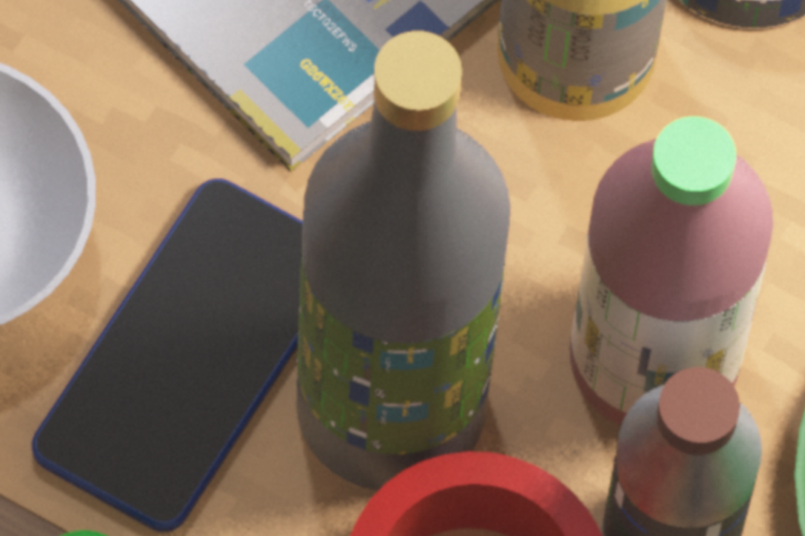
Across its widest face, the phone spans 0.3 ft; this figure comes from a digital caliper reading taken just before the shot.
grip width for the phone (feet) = 0.3
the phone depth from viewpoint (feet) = 9
